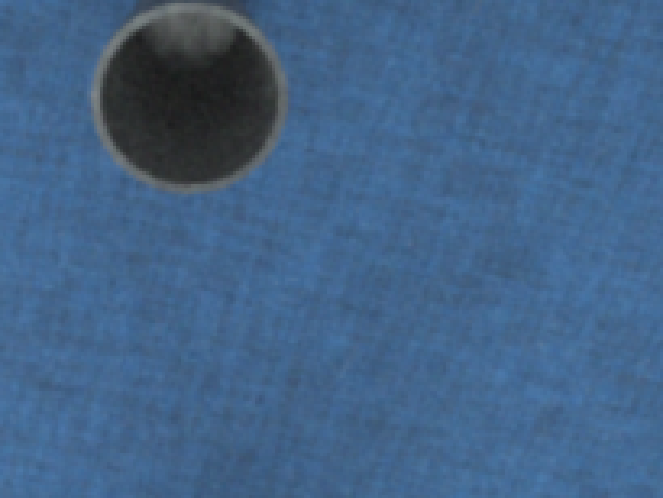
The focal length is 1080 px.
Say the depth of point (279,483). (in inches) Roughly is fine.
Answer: Roughly 22 in
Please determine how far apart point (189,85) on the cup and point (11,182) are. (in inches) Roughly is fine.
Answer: Roughly 4 in
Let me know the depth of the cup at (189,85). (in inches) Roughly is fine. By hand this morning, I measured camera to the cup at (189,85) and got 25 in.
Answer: 25 in
